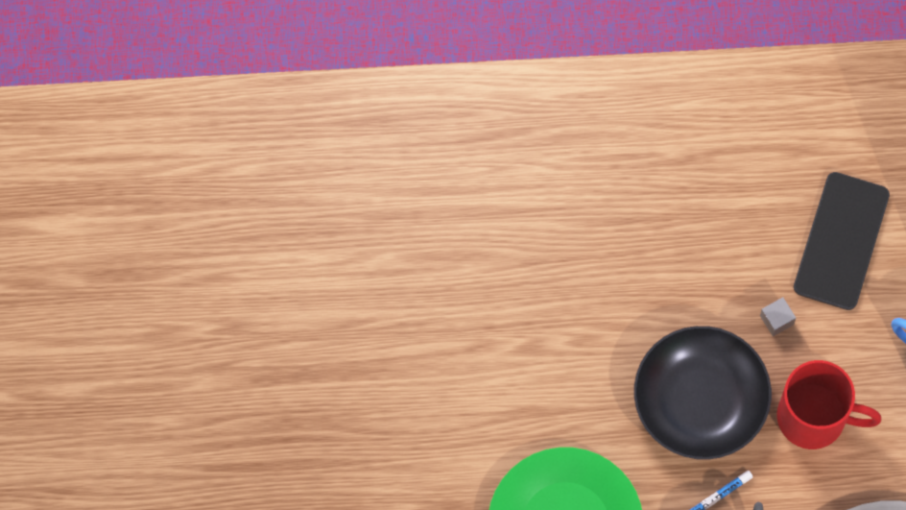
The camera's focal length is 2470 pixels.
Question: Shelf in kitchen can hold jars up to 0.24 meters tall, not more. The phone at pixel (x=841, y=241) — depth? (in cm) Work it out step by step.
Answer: True span ≈ 15.9 cm
Endpoints: (822, 301), (860, 179)
Span in the image = √((860 − 822)² + (301 − 179)²) = 128 px
Depth = focal length × true span ÷ span in the image = 2470 × 15.9 ÷ 128 = 306.8 cm
